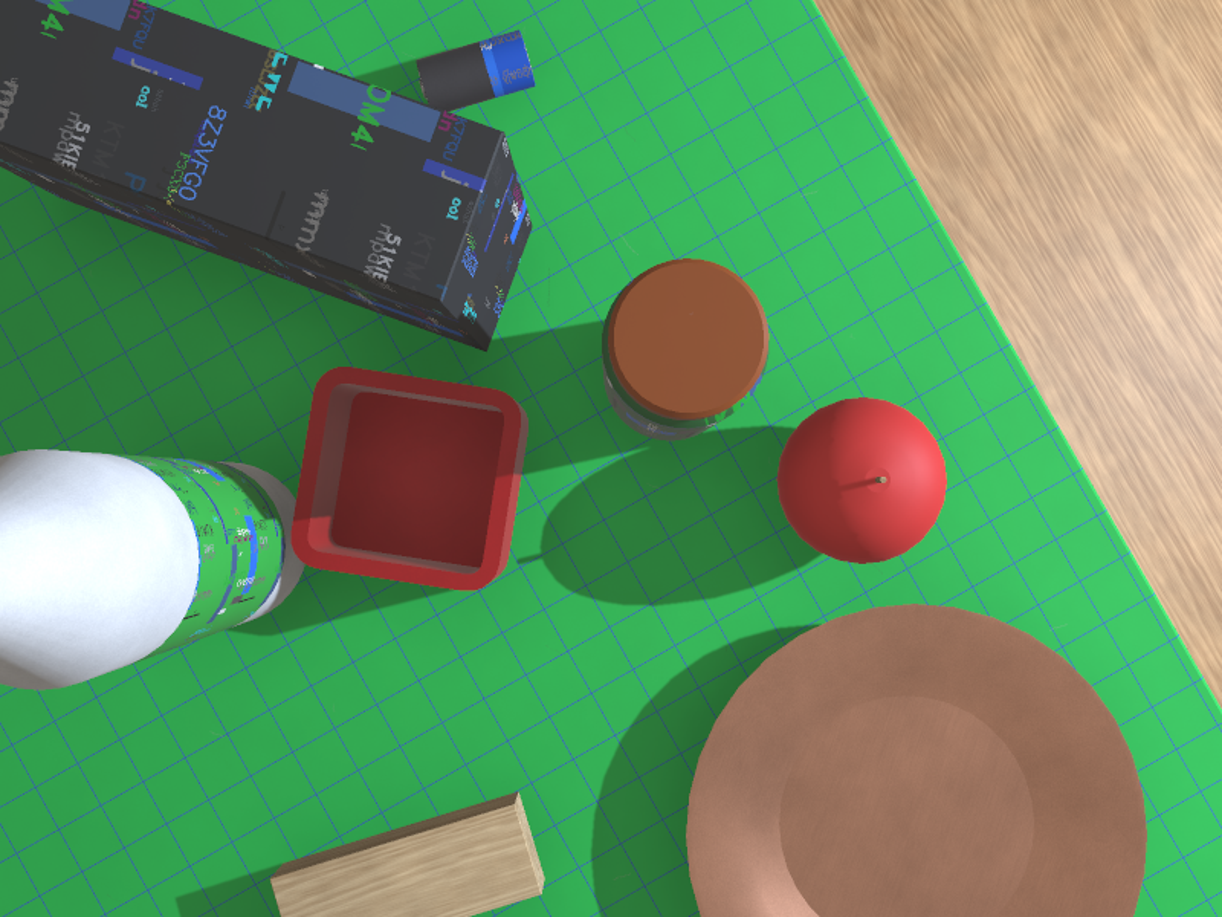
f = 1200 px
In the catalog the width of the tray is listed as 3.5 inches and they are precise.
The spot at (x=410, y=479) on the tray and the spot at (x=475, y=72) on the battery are 7.1 inches apart.
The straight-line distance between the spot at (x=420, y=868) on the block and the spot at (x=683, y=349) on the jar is 10.3 inches.
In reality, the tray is 3.5 inches wide.
